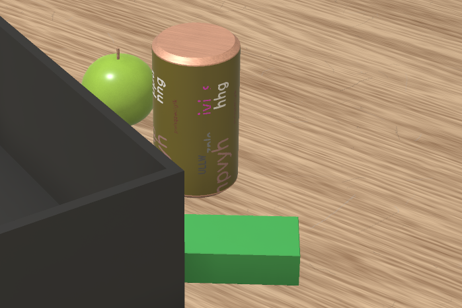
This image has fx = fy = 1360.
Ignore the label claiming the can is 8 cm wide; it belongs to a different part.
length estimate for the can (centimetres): 13
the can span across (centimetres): 6
